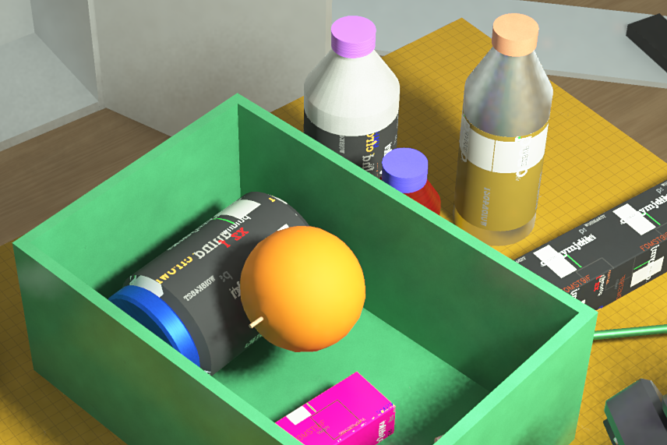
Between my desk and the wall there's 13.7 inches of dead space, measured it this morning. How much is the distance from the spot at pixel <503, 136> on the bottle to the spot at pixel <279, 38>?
39.5 inches
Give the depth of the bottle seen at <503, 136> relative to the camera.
44 inches
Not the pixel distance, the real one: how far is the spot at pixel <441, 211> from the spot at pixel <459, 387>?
6.8 inches
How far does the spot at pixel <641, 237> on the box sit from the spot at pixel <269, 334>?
11.4 inches
